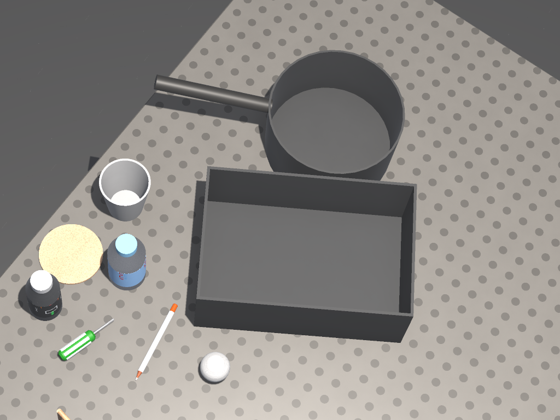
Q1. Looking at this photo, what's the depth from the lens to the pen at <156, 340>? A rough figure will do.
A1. Around 7 ft.

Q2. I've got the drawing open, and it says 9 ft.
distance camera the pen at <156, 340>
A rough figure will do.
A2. The depth is 9 ft.

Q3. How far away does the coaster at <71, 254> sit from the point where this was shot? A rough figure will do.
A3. It's 9 ft away.

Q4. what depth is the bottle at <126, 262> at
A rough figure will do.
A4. Depth: 9 ft.

